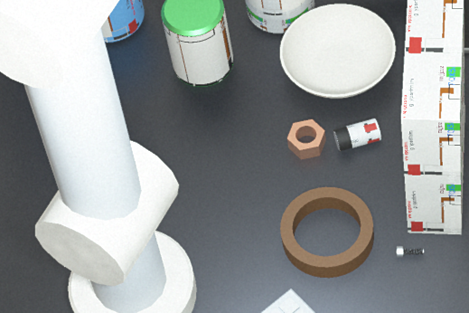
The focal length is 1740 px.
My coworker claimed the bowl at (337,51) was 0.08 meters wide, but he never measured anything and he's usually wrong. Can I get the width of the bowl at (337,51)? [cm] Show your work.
Depth ≈ 206.5 cm
Opposite edges: (280, 51), (394, 51)
Span in the image = 394 - 280 = 114 px
Physical span = depth × span in the image / focal length = 206.5 × 114 / 1740 = 13.5 cm
